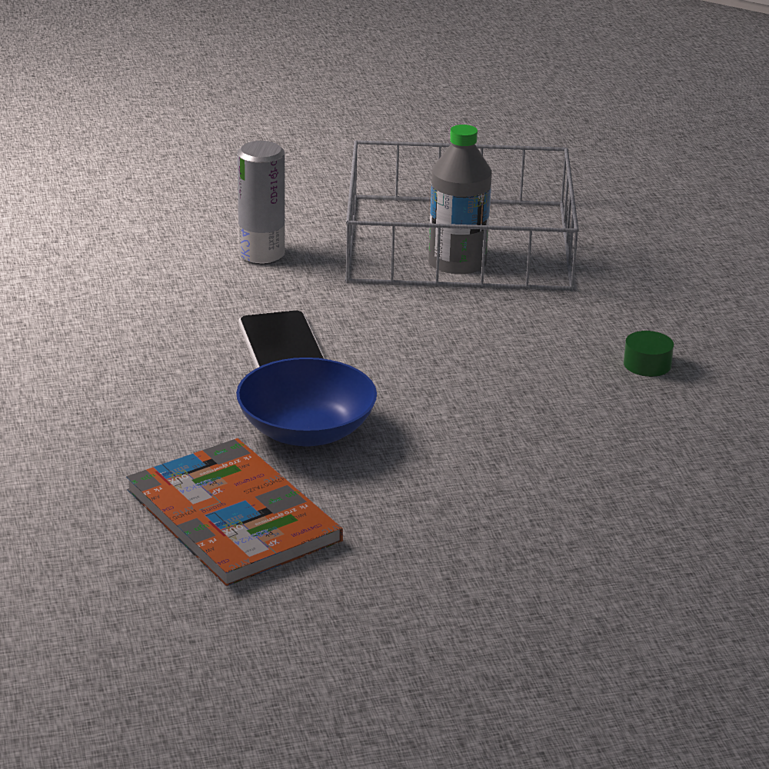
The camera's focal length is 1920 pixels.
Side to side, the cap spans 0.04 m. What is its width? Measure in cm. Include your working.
Real size = 4.0 cm (given)
Answer: 4.0 cm
